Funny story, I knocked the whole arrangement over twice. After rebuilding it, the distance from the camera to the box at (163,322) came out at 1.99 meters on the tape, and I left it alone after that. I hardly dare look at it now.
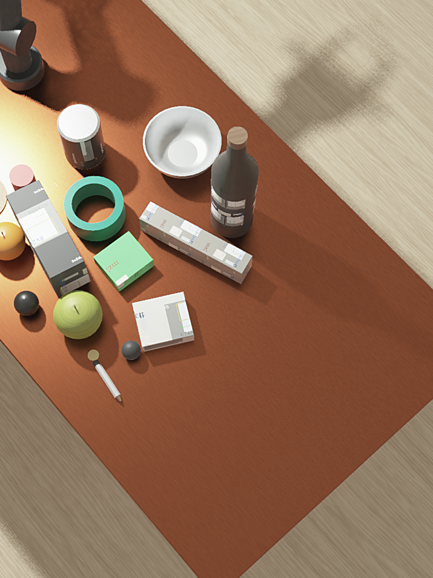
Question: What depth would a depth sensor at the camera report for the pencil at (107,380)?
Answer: 1.97 meters

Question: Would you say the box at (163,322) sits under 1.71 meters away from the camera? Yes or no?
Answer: no

